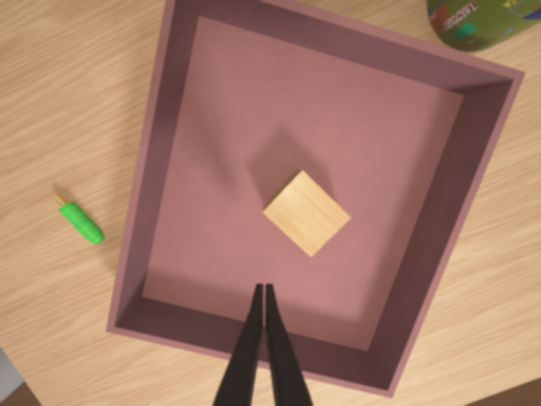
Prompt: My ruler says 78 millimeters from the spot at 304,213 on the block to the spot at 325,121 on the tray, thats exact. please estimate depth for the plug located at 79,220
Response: The camera is 206 millimeters from the plug located at 79,220.

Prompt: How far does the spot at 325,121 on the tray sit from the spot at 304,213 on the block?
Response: 78 millimeters

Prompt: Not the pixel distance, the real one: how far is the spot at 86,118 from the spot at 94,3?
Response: Straight line: 85 millimeters.

